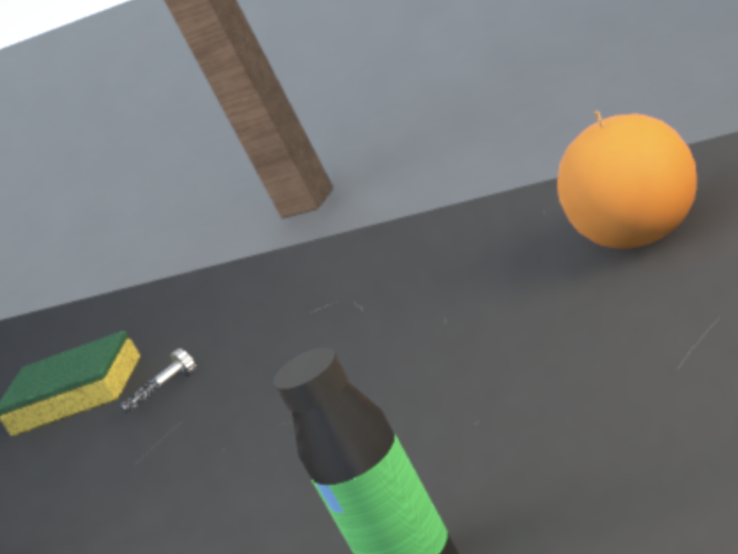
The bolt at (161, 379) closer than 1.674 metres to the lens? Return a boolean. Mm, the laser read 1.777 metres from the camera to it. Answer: False
